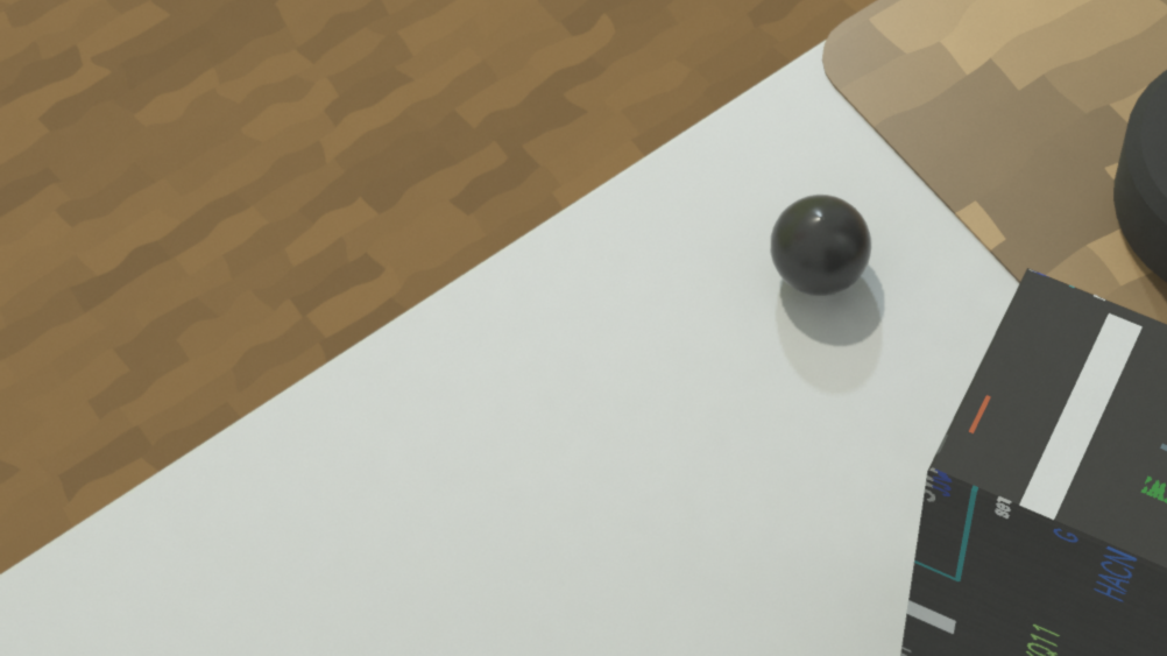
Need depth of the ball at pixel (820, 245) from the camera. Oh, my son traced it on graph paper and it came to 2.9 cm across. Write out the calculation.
Physical size = 2.9 cm (as stated)
Opposite edges: (770, 245), (870, 245)
Size in the image = 870 - 770 = 100 px
Focal length ≈ 2480 px
Depth = focal length × physical size / size in the image = 2480 × 2.9 / 100 = 71.9 cm
